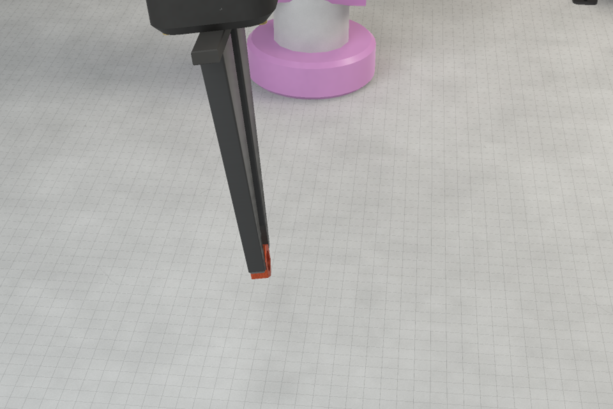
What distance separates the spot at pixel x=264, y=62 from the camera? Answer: 104.5 cm
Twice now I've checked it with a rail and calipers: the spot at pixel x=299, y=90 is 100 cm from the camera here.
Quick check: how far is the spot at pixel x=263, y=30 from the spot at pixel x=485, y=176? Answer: 25.7 cm
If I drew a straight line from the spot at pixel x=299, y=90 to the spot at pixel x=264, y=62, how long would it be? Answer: 3.8 cm
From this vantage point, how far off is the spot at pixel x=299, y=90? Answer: 100 cm
